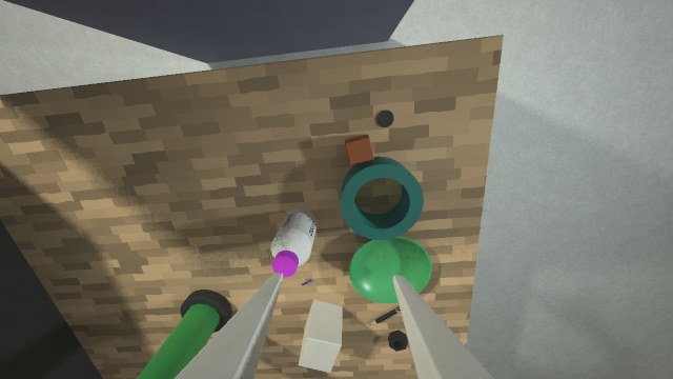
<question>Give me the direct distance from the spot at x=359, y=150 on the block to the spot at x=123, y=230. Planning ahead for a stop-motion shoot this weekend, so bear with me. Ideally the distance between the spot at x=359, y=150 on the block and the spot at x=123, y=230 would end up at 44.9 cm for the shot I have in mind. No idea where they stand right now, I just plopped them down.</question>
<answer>About 42.4 cm.</answer>
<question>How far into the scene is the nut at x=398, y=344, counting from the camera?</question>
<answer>About 45.7 cm.</answer>
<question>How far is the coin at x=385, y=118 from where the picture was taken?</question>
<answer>About 32.3 cm.</answer>
